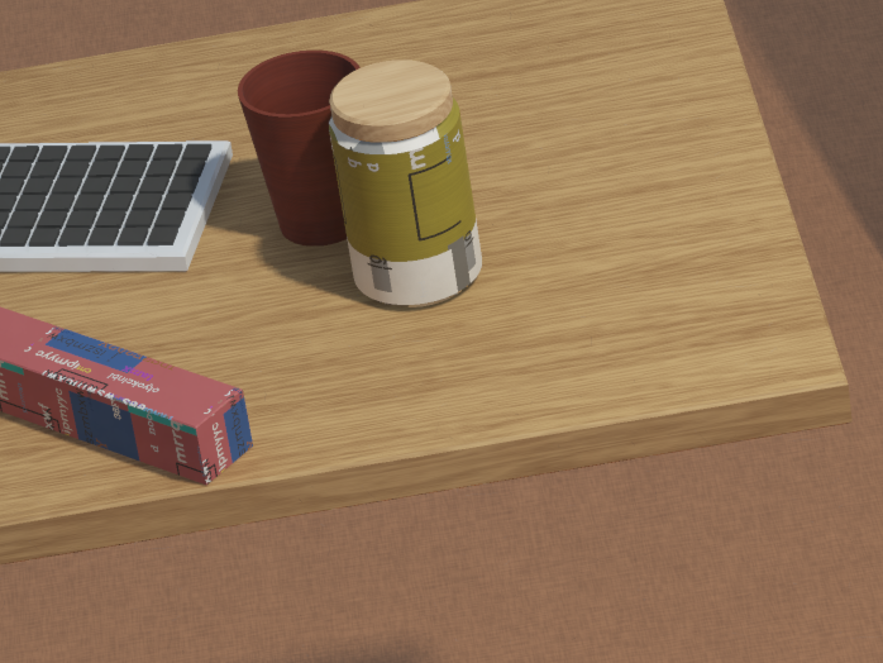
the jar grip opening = 8 cm
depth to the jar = 287 cm
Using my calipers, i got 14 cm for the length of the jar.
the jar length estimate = 14 cm
